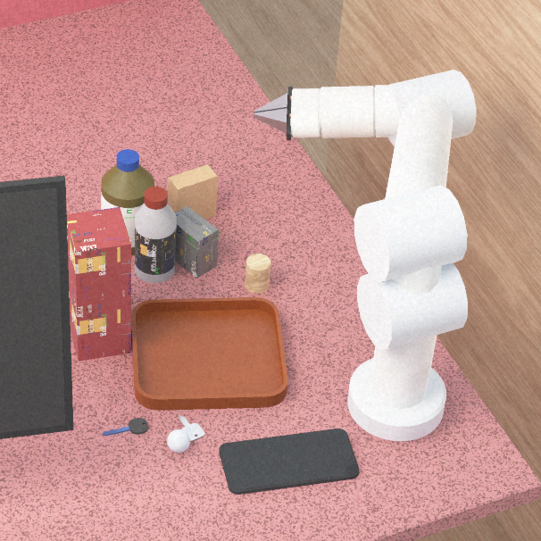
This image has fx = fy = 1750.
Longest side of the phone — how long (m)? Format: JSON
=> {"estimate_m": 0.16}
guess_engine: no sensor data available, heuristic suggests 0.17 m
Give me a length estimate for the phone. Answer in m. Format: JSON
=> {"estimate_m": 0.16}
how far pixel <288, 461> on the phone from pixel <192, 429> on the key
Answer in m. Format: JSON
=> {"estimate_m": 0.13}
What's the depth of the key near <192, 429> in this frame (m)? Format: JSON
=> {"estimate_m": 2.13}
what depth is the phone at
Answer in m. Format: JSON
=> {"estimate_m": 2.09}
